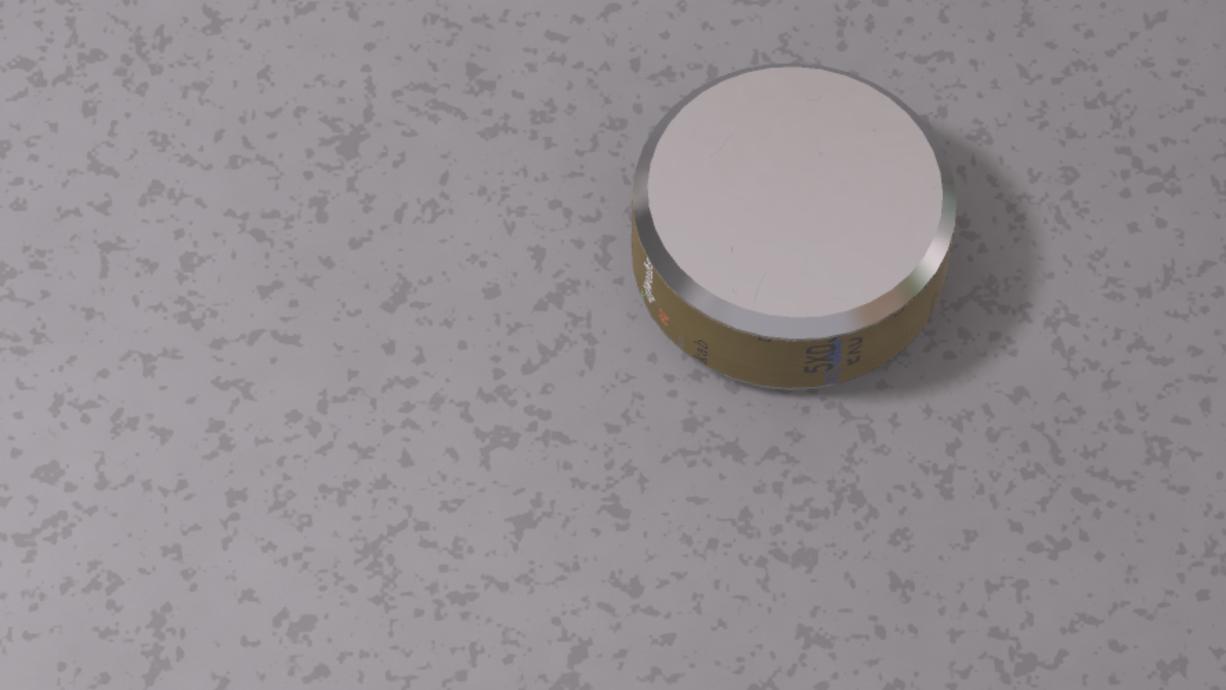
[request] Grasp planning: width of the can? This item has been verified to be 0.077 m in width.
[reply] 0.077 m
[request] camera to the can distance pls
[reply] 0.73 m
